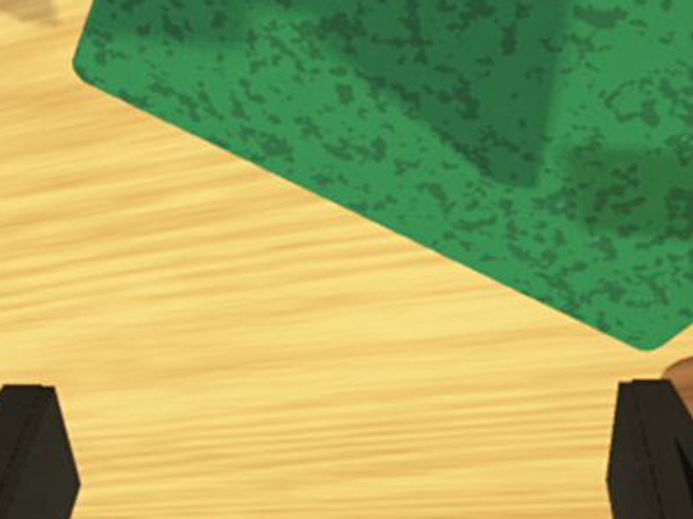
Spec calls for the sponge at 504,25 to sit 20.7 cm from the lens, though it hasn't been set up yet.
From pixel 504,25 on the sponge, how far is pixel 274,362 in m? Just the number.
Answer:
0.147
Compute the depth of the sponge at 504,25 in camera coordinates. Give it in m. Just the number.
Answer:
0.15
